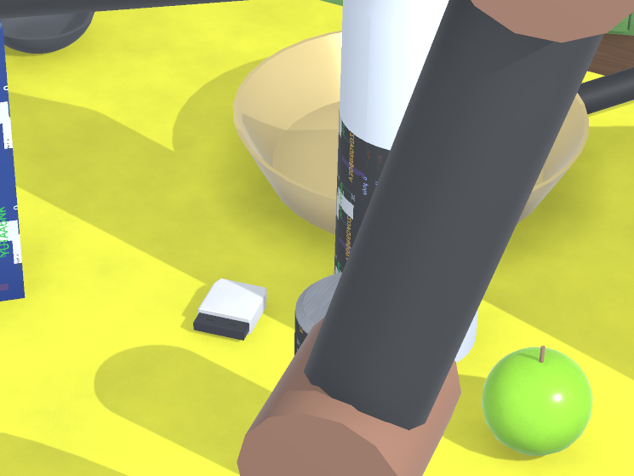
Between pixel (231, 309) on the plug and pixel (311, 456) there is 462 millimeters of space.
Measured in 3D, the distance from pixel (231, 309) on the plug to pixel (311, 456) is 462 millimeters.
